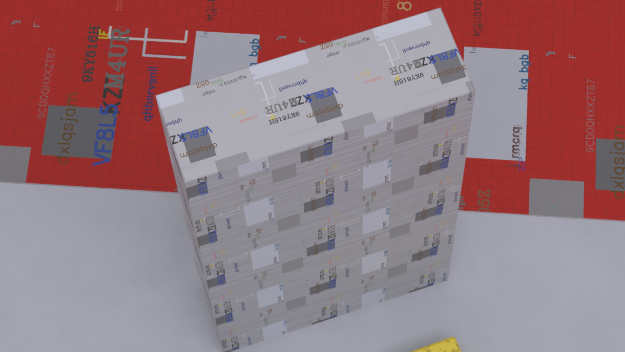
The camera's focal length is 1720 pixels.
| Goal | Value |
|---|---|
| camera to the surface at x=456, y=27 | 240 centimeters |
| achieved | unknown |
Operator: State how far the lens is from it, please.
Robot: 231.9 centimeters
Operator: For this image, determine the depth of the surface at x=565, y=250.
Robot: 130.2 centimeters
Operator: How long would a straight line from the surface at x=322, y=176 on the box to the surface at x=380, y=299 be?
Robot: 26.3 centimeters
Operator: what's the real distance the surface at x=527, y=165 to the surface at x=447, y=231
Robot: 105.5 centimeters
